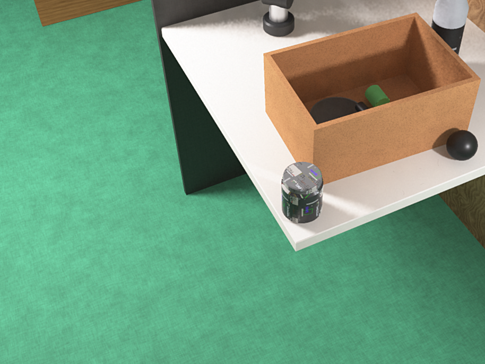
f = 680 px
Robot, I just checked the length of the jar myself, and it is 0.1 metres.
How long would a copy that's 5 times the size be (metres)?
0.5
